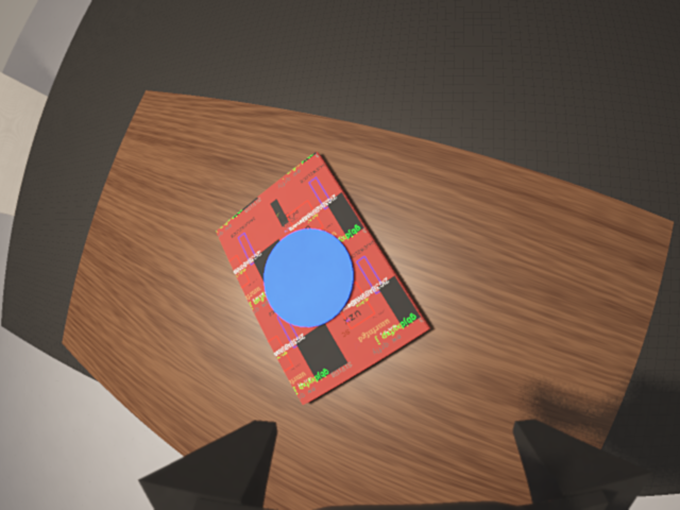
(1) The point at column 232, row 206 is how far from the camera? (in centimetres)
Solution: ~41.5cm
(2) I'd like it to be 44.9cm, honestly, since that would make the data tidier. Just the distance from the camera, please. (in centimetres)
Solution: ~41.5cm
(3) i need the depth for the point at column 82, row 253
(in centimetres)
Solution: ~51.4cm
